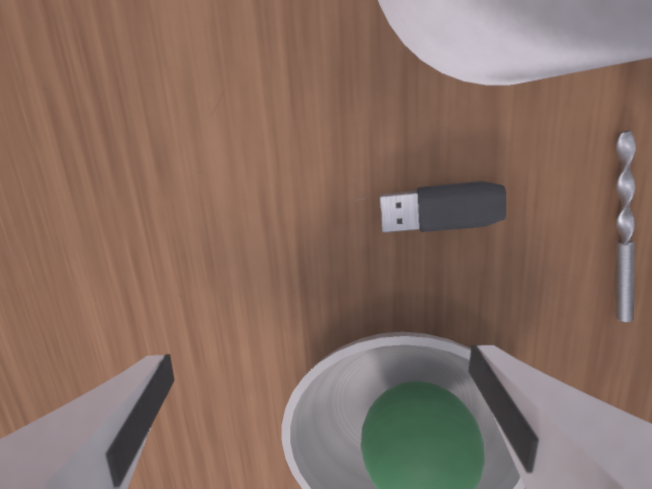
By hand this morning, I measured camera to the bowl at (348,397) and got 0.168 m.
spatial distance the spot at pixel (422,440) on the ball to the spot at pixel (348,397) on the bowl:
0.048 m.
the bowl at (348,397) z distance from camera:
0.168 m.
